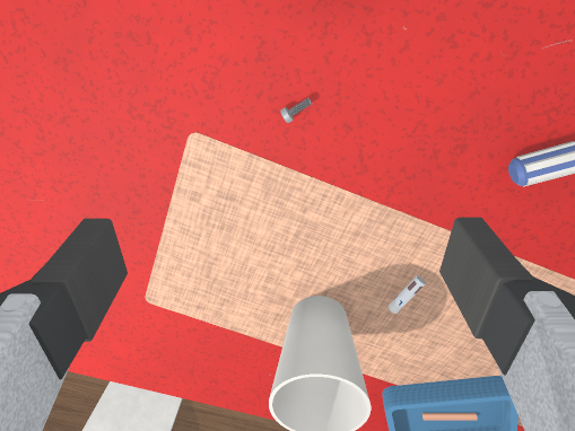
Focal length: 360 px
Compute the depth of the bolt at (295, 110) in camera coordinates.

about 0.261 m

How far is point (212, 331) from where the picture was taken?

about 0.397 m

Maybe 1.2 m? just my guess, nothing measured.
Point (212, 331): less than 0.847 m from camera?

yes

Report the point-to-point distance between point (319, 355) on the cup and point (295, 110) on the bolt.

about 0.192 m

